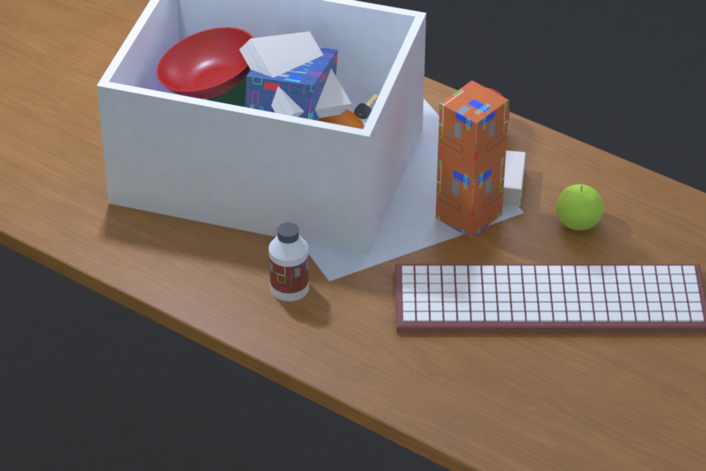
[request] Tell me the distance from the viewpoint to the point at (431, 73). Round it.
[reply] 479 cm
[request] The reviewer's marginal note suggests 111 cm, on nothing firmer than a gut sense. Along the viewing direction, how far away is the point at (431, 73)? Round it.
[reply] 479 cm
